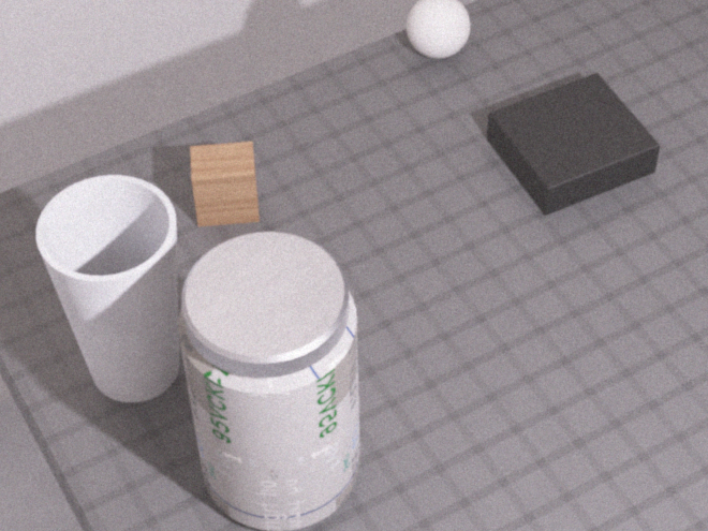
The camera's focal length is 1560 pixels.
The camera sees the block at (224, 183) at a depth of 87.4 cm.
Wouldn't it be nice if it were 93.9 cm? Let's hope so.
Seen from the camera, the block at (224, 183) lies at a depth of 87.4 cm.
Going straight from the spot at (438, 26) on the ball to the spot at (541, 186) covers 13.3 cm.
